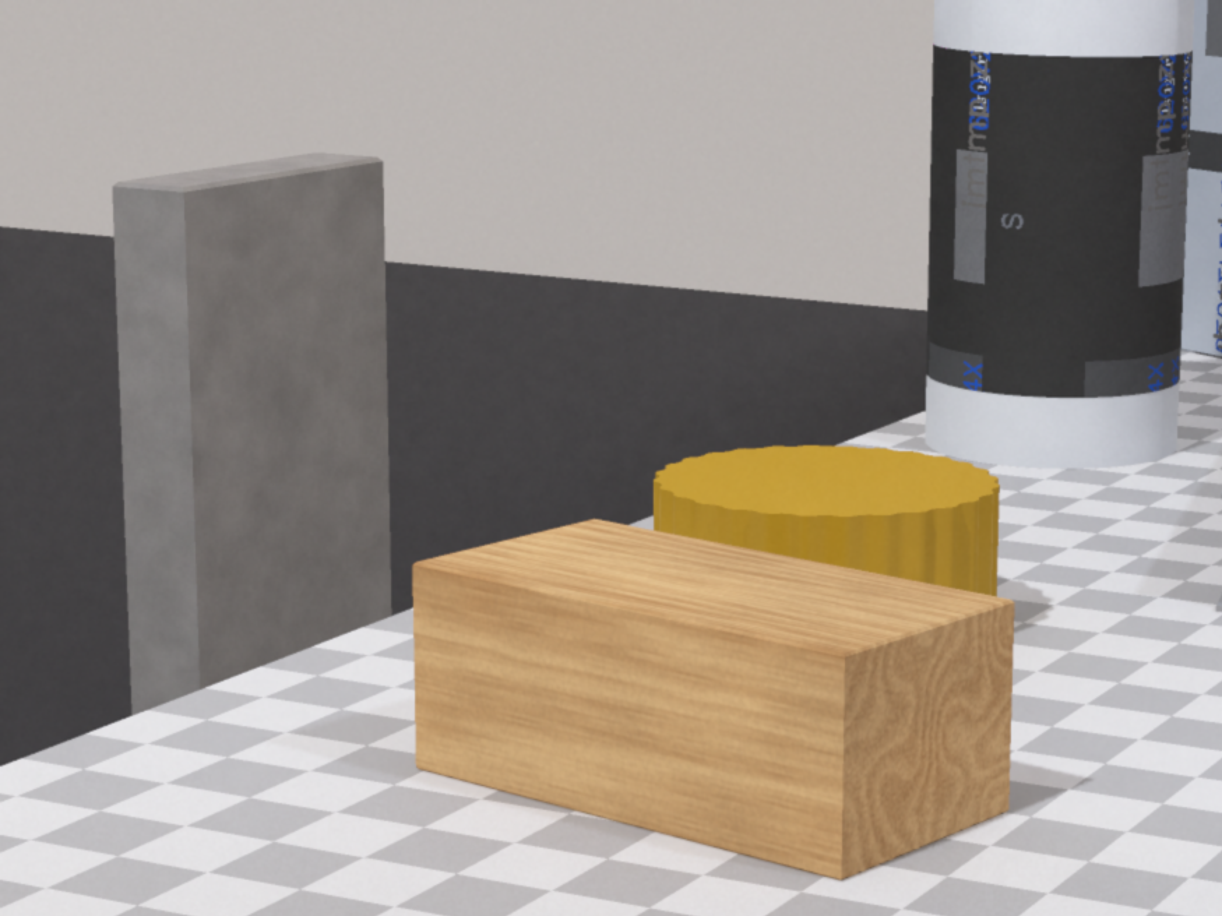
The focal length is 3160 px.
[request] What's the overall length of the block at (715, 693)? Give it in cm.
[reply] 8.5
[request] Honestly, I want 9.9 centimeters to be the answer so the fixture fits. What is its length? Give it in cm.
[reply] 8.5
